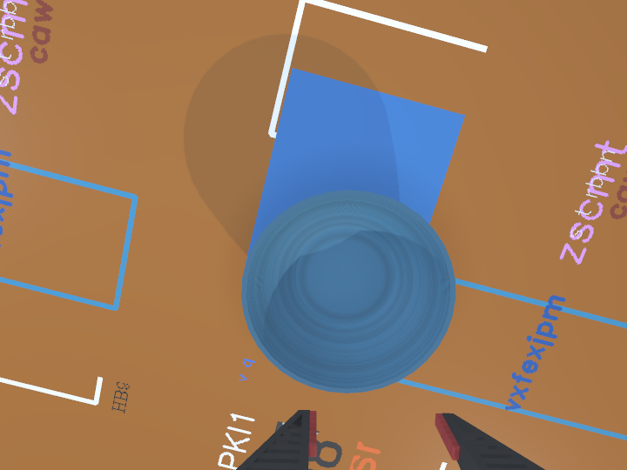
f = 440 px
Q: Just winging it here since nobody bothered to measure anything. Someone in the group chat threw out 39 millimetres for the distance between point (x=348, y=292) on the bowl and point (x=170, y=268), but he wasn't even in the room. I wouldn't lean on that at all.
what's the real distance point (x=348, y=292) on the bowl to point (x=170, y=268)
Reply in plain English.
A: Approximately 117 millimetres.
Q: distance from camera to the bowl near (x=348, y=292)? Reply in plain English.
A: It's roughly 284 millimetres from the lens.
